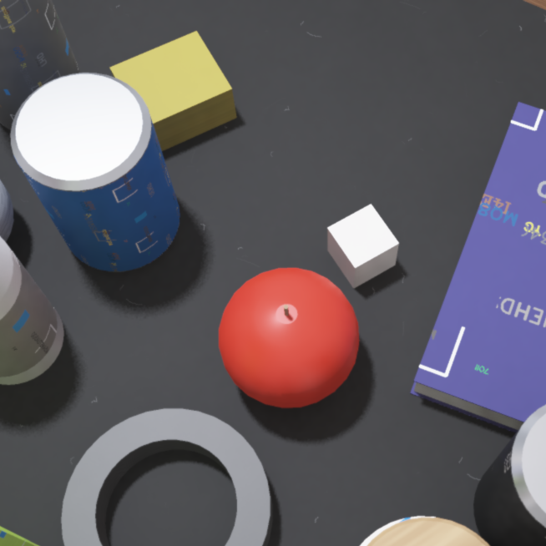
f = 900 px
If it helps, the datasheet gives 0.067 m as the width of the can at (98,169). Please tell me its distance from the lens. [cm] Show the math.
Real size = 6.7 cm (as stated)
Edge pixels: (43, 206), (157, 137)
Size in pixels = sqrt((157 - 43)^2 + (206 - 137)^2) = 133 px
Depth = focal length * real size / size in pixels = 900 * 6.7 / 133 = 45.3 cm
